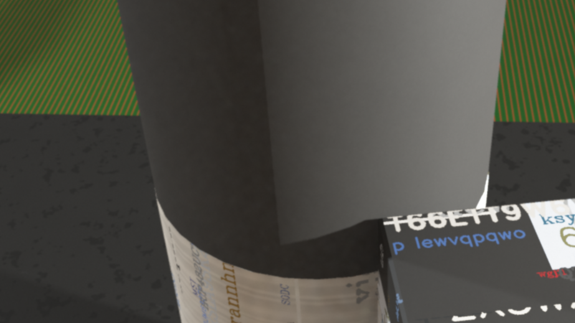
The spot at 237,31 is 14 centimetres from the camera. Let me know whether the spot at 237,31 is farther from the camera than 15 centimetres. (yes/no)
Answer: no
